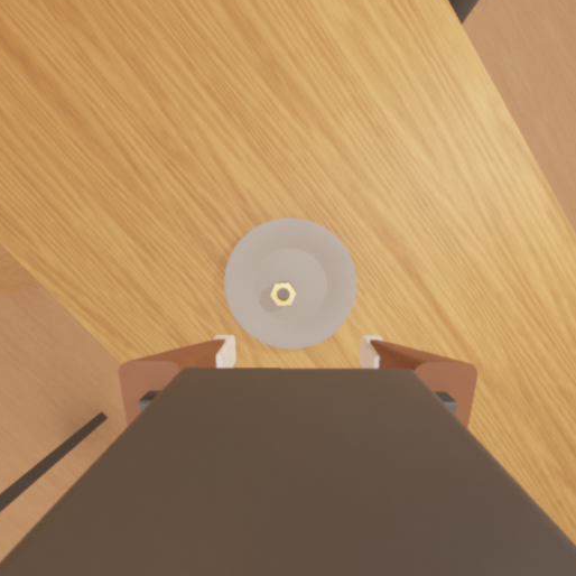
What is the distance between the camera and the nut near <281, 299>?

42.4cm.

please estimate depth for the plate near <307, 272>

42.2cm.

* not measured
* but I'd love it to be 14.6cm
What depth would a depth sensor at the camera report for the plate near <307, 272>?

42.2cm.

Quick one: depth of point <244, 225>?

42.1cm.

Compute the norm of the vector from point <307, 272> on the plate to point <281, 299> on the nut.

6.7cm.

